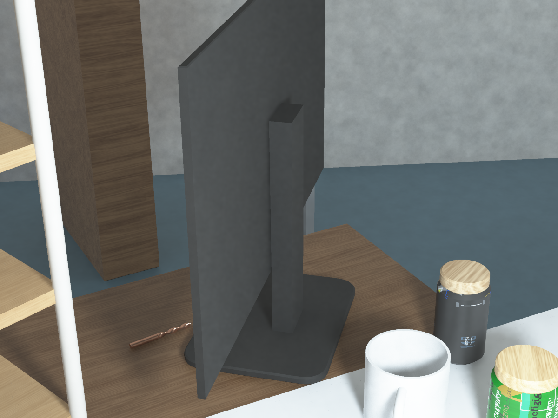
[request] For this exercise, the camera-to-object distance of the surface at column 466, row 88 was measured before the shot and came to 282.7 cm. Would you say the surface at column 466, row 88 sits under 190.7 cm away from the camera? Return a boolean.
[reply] False
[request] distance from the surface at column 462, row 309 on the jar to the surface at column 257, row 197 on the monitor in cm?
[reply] 21.3
